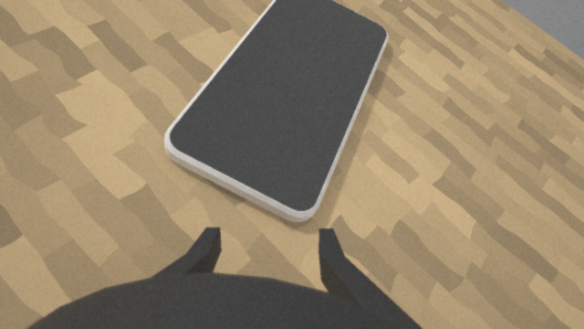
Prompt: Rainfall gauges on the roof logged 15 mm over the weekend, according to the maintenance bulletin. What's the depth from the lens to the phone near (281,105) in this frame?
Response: 181 mm

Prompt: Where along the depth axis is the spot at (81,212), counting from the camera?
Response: 140 mm

